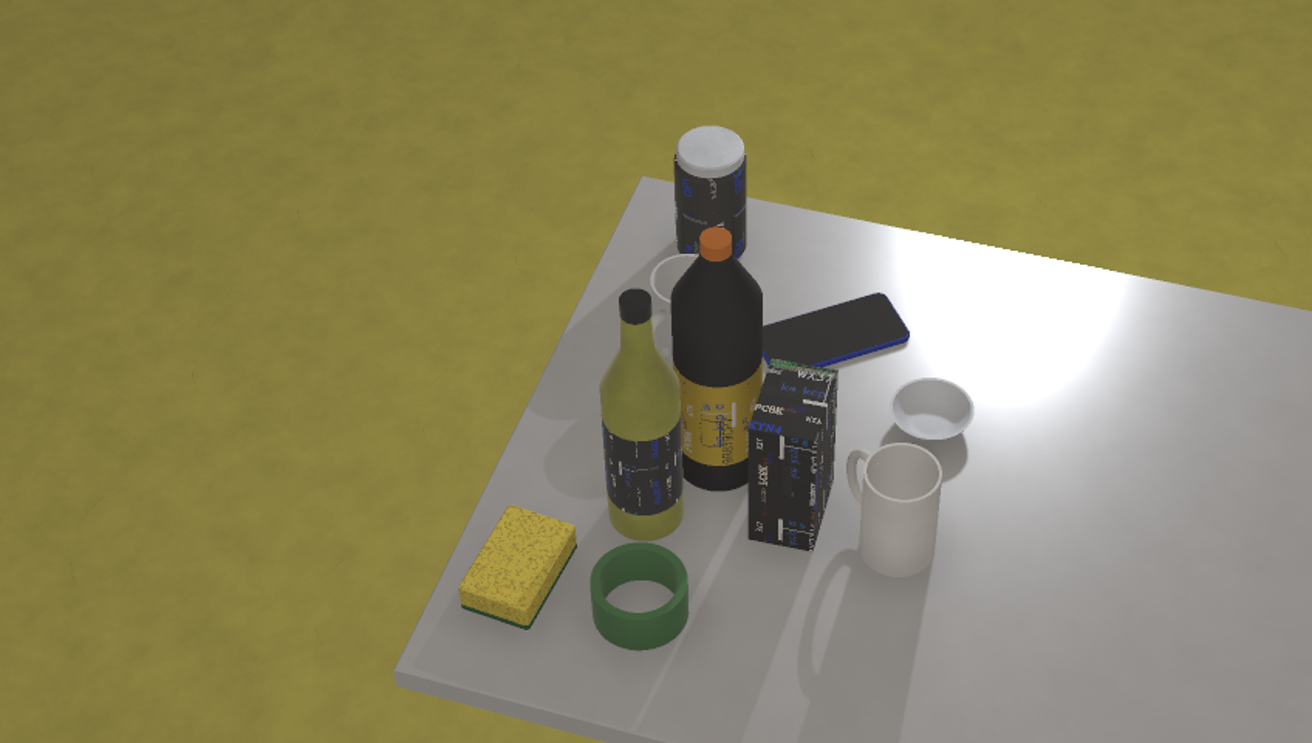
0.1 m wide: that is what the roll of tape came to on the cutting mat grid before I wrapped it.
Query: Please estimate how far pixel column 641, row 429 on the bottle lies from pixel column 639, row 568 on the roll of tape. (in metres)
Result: 0.17 m
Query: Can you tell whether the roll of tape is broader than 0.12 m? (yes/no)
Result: no
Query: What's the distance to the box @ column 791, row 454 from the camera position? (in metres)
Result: It's 2.3 m away.
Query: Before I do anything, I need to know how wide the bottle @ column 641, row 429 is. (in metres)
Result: 0.08 m
